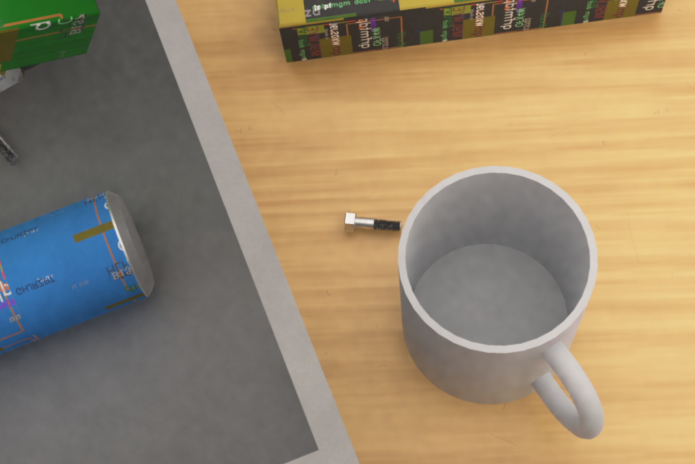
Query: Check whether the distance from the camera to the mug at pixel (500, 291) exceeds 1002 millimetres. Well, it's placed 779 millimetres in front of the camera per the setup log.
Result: No.
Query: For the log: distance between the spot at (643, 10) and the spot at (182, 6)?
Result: 322 millimetres.
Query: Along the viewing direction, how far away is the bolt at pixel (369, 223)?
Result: 796 millimetres.
